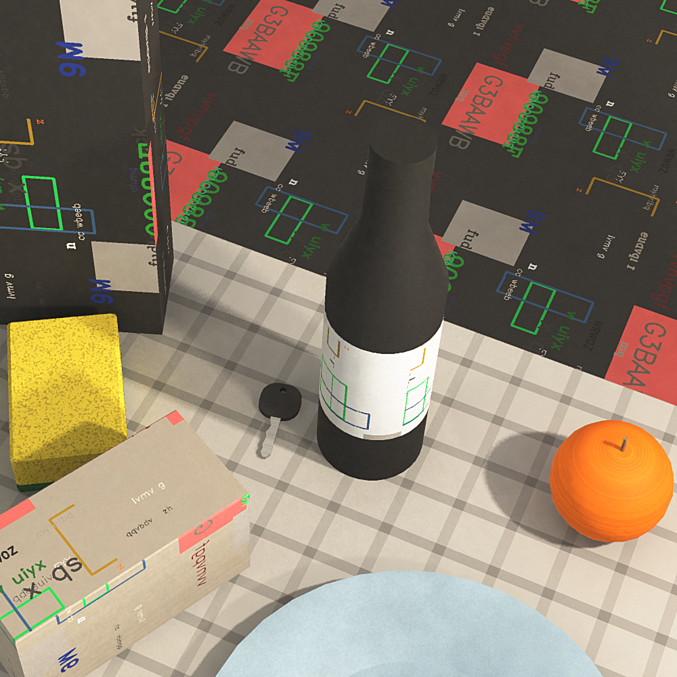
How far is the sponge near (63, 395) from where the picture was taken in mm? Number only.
786

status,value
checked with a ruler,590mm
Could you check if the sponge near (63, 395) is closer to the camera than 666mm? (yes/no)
yes

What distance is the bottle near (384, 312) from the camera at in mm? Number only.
517

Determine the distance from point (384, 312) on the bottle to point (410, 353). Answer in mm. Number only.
26

